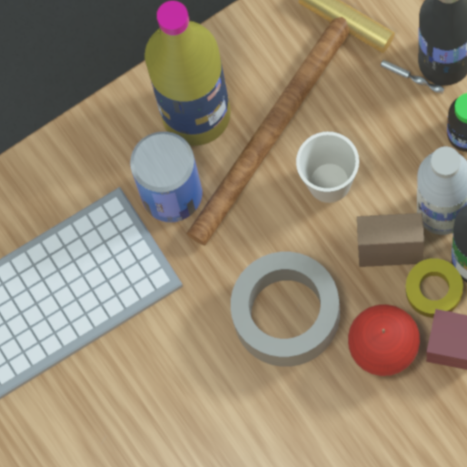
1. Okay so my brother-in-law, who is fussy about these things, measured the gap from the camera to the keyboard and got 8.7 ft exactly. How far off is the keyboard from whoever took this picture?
8.7 ft
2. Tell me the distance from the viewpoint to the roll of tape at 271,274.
8.7 ft
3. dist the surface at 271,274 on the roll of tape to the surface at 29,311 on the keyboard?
0.9 ft
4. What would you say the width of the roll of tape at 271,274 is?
0.4 ft
